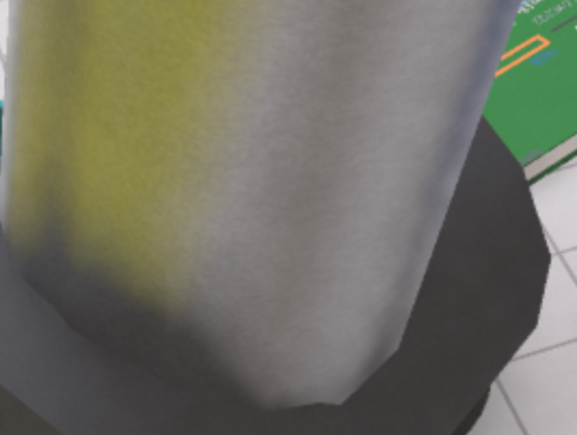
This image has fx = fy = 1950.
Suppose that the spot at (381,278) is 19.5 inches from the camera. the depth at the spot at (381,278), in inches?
The stated value is 19.5 inches.
